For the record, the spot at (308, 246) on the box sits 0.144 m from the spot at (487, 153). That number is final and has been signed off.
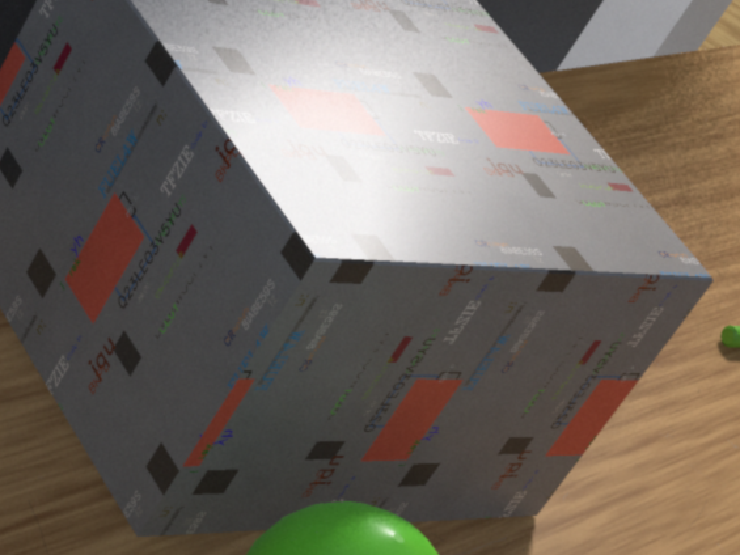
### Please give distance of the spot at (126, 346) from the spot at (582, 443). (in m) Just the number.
0.209

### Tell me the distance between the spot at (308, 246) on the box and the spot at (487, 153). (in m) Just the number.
0.144

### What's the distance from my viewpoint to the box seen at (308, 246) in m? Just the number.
0.771

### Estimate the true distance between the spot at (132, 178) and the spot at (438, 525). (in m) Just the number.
0.197

